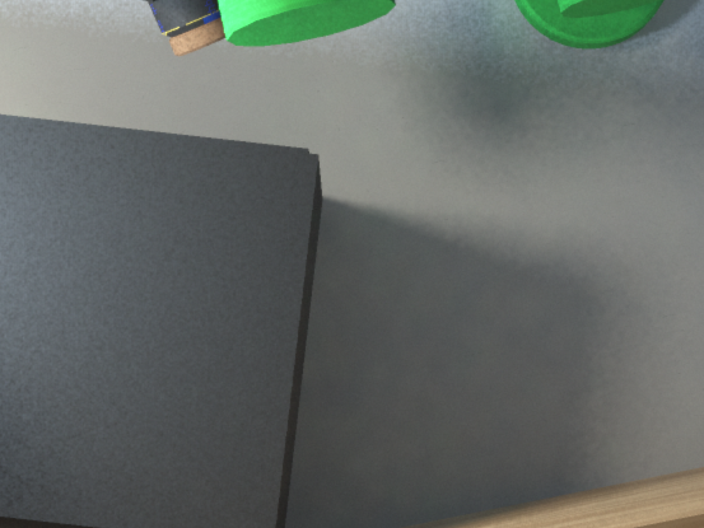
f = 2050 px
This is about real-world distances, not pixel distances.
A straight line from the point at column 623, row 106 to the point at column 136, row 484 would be 59 centimetres long.
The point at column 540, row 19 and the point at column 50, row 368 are 56 centimetres apart.
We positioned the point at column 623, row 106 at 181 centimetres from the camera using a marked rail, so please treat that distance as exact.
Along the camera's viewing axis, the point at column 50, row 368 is 149 centimetres out.
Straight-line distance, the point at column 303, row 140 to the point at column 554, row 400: 32 centimetres.
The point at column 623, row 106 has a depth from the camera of 181 centimetres.
